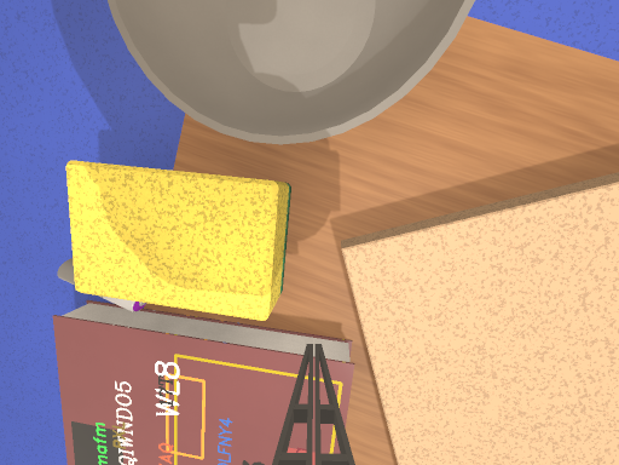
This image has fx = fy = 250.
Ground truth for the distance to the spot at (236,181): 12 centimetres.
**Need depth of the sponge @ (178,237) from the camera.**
It's 12.8 centimetres away.

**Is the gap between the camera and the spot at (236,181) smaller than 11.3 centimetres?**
nope

